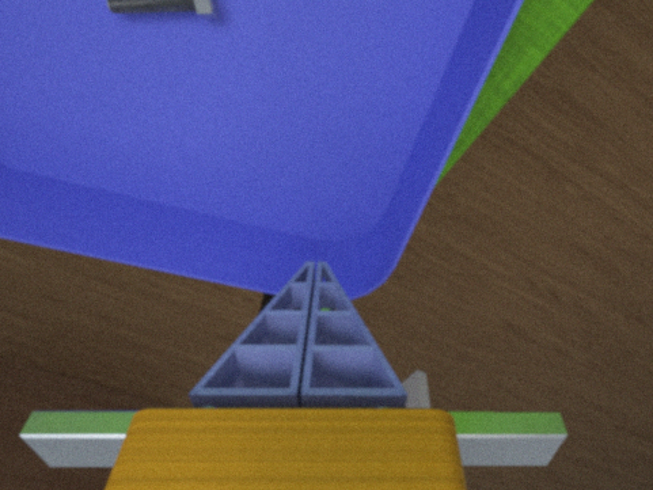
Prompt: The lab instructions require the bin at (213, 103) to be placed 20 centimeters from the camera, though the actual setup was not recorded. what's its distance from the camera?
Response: 26.5 centimeters

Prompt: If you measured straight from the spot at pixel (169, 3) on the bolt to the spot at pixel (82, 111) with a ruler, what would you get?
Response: 9 centimeters

